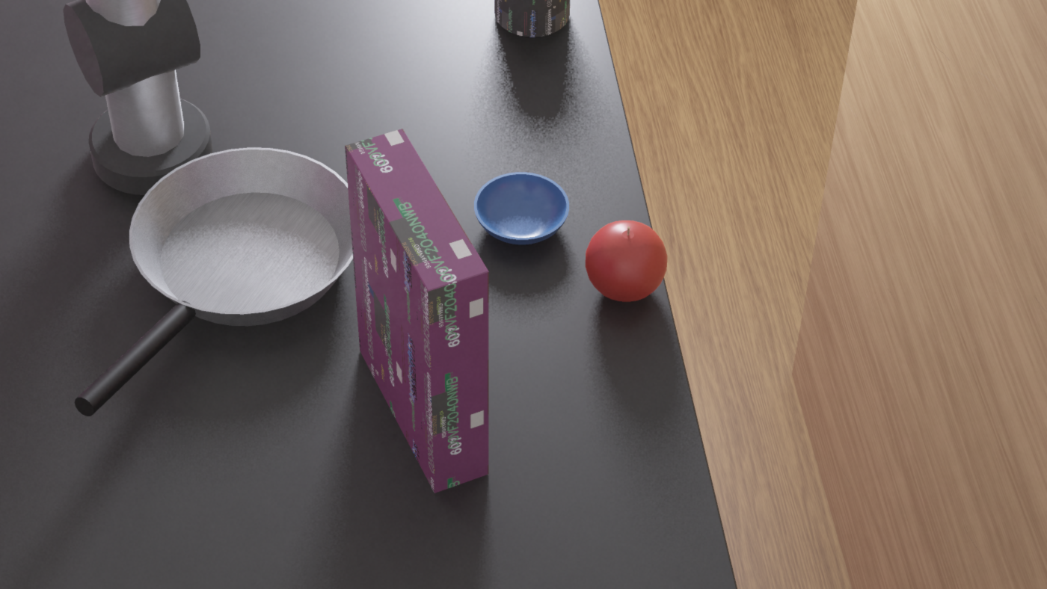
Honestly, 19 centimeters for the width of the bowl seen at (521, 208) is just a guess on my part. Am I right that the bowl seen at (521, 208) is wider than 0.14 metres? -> No
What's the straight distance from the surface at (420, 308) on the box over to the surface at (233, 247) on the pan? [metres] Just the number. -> 0.44
